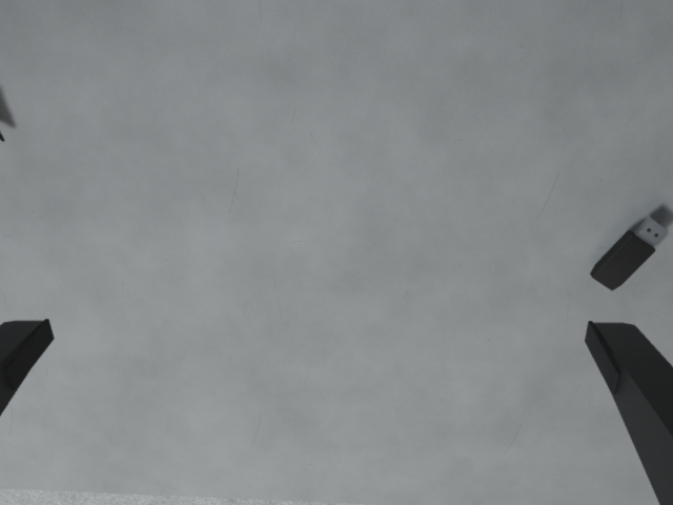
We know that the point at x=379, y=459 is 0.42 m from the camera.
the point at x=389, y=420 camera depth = 0.404 m
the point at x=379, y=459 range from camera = 0.42 m
